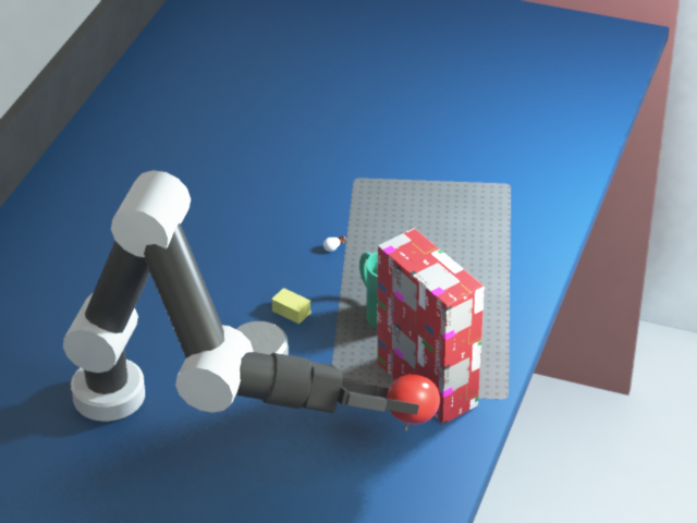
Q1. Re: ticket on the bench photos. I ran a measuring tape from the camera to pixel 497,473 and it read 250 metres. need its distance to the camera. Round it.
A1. Roughly 3.7 metres. The 250 metres figure must have the wrong number or unit.

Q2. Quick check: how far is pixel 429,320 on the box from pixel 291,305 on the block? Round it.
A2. 0.3 metres

